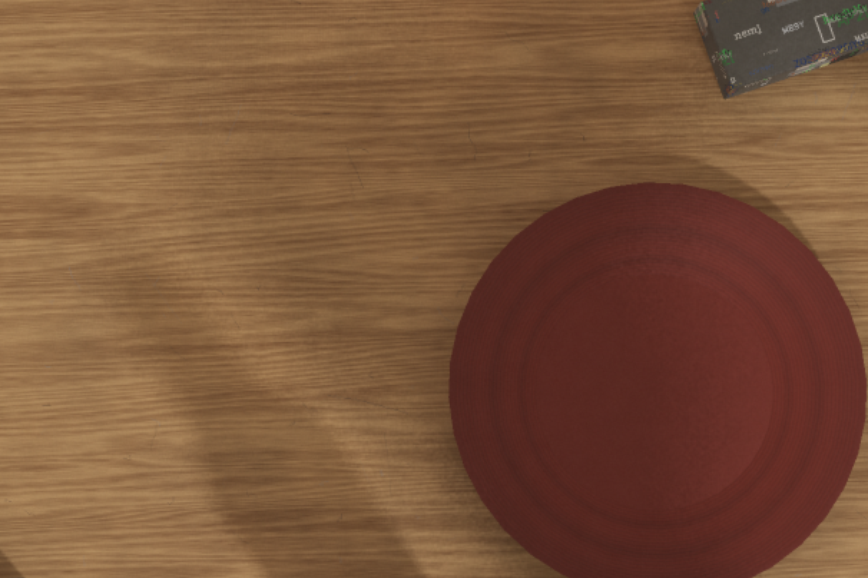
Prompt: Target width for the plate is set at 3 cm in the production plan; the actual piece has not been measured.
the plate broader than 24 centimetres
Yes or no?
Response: No

